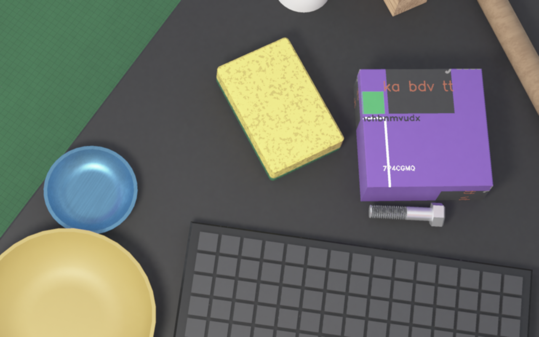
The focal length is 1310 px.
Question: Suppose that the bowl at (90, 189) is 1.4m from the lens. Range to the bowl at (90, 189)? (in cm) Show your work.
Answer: Distance from the camera ≈ 140.0 cm (as stated)
There's nothing to calculate: the depth is 140.0 cm.
